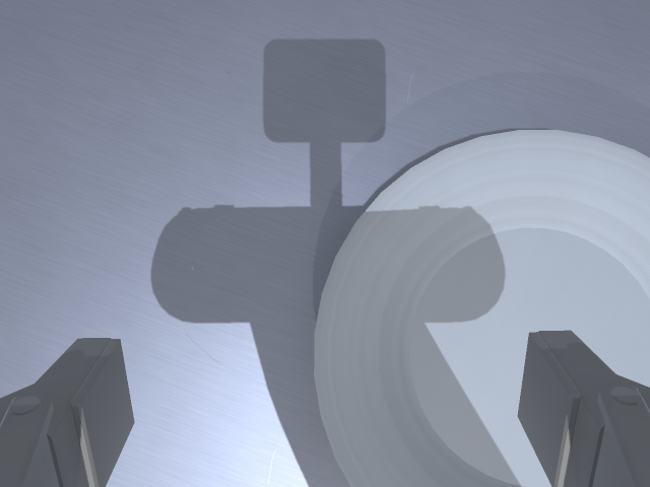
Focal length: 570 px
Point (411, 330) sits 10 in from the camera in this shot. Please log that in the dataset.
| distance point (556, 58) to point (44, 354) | 10.8 in |
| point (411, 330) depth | 10 in |
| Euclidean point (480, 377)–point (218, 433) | 4.7 in |
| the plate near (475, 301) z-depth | 10.1 in |
